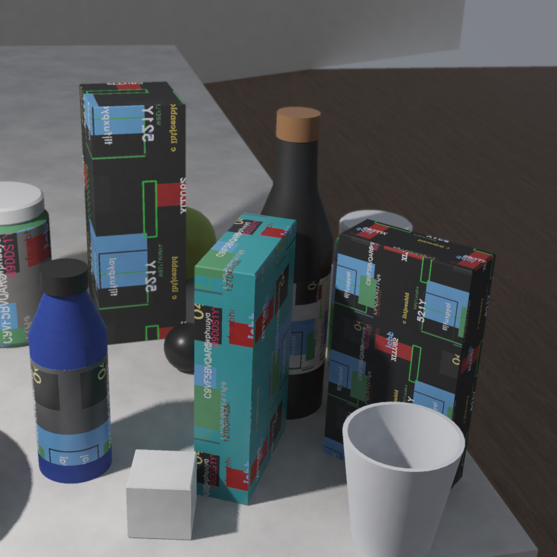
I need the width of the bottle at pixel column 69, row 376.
about 49 mm
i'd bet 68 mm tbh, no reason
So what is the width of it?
about 49 mm
